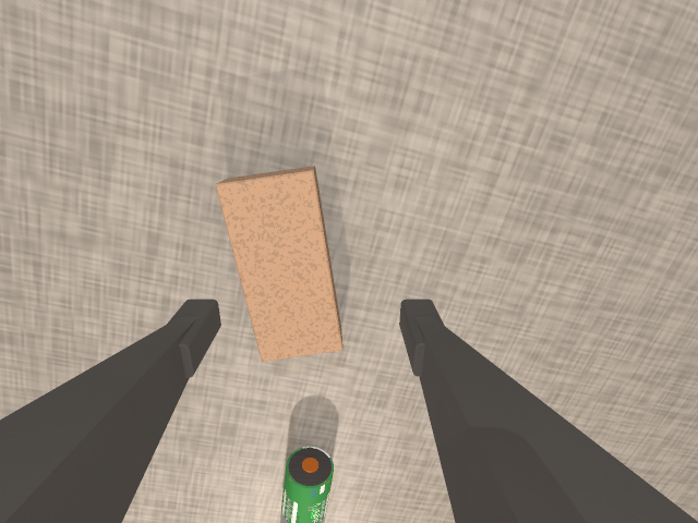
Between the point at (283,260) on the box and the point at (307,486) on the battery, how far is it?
about 154mm
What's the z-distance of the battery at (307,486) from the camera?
about 232mm
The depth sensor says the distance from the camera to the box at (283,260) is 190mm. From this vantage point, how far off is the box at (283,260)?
190mm
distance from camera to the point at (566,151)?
about 202mm
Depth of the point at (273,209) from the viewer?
about 180mm
